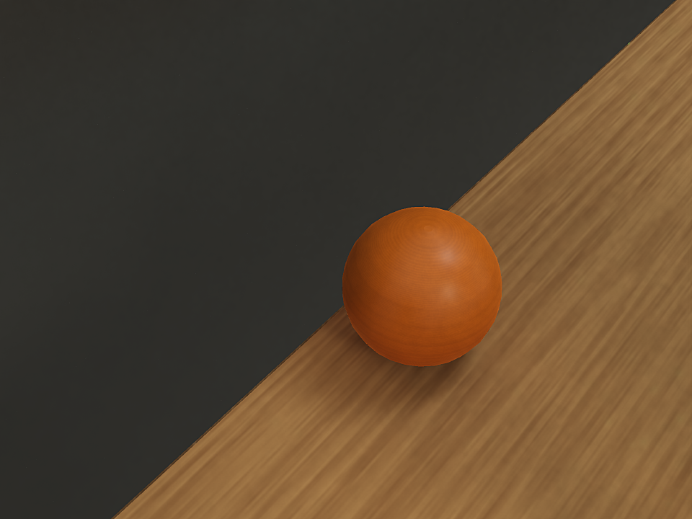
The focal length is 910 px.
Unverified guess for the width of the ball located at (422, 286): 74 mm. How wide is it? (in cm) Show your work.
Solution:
Distance ≈ 36.9 cm
Edge pixels: (365, 230), (478, 342)
Apparent size = √((478 − 365)² + (342 − 230)²) = 159 px
True size = distance × apparent size ÷ focal length = 36.9 × 159 ÷ 910 = 6.4 cm
